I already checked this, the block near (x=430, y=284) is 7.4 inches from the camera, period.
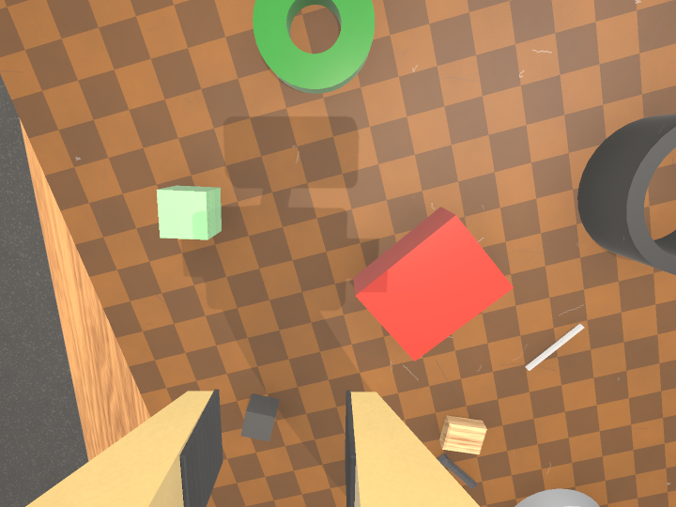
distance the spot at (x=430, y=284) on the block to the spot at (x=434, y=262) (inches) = 0.4
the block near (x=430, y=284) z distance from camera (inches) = 7.4
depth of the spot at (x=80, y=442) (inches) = 39.6
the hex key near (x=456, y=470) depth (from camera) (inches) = 9.6
